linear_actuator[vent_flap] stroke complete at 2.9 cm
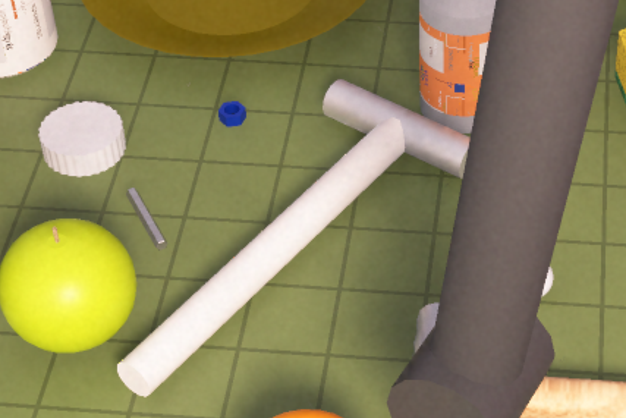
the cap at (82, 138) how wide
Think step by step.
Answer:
Depth ≈ 105.9 cm
Edge pixels: (41, 147), (121, 131)
Apparent size = √((121 − 41)² + (147 − 131)²) = 82 px
Focal length ≈ 1630 px
Real size = depth × apparent size ÷ focal length = 105.9 × 82 ÷ 1630 = 5.3 cm
